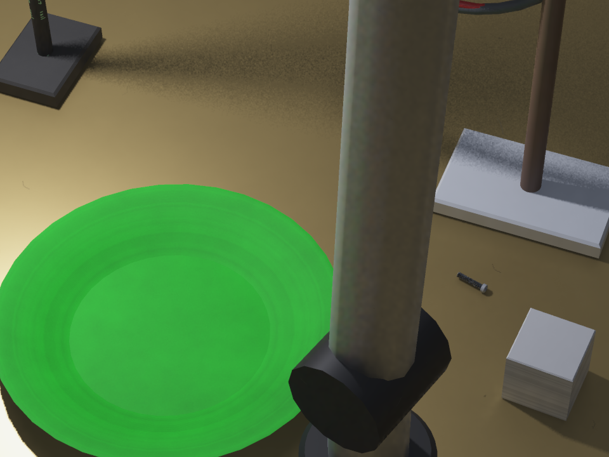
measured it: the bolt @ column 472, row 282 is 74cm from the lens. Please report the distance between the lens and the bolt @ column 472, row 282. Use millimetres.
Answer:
740
